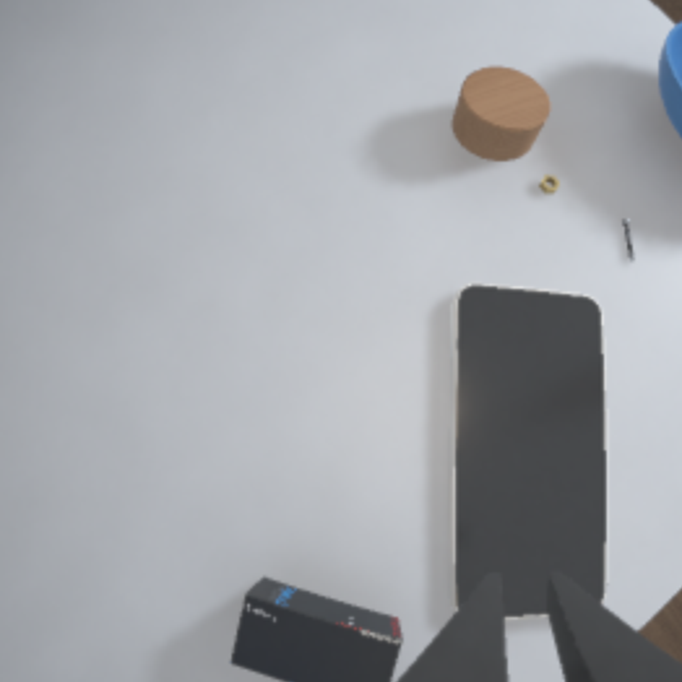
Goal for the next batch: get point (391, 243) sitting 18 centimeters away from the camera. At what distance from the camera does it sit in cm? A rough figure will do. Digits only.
25
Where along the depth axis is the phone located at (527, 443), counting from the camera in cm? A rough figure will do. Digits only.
21
